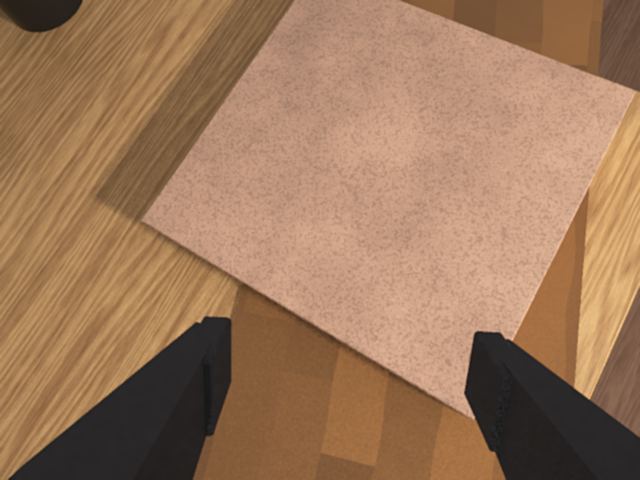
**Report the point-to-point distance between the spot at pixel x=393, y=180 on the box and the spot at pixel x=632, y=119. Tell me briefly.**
About 194 millimetres, straight-line.

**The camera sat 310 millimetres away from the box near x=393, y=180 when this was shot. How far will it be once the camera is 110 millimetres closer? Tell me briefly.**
That would be 200 millimetres.

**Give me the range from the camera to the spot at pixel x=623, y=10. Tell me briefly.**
1092 millimetres.

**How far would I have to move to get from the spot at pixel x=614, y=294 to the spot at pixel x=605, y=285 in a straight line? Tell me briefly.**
Straight line: 8 millimetres.

